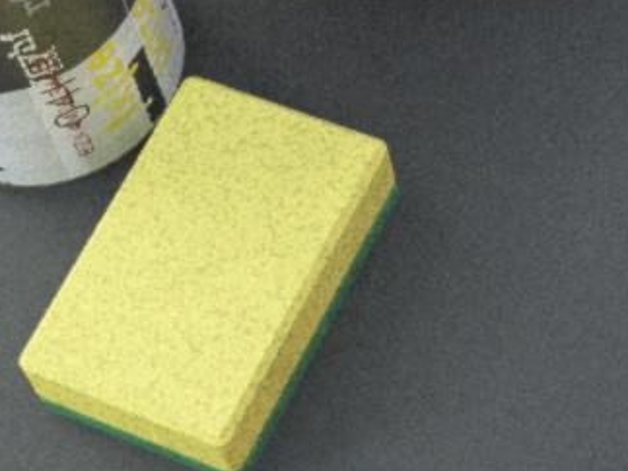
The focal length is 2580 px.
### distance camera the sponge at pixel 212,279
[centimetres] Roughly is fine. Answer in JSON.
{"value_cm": 63}

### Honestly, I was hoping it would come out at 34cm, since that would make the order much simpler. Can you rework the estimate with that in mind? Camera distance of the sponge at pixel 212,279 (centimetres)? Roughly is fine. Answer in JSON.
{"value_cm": 63}

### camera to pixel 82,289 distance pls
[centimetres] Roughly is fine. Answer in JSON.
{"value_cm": 63}

